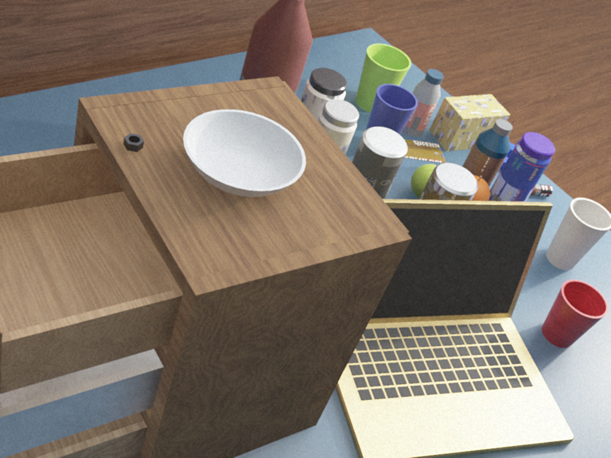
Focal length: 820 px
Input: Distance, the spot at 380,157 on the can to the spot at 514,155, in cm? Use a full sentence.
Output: Measured in 3D, the distance from the spot at 380,157 on the can to the spot at 514,155 is 24.7 cm.
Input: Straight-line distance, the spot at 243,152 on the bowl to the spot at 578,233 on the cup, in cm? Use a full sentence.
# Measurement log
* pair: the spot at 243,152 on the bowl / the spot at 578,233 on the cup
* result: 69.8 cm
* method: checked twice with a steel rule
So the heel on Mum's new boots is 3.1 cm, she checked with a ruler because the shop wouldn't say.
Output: Going straight from the spot at 243,152 on the bowl to the spot at 578,233 on the cup covers 69.8 cm.
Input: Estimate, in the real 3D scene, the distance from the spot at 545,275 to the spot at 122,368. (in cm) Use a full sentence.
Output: Measured in 3D, the distance from the spot at 545,275 to the spot at 122,368 is 76.1 cm.
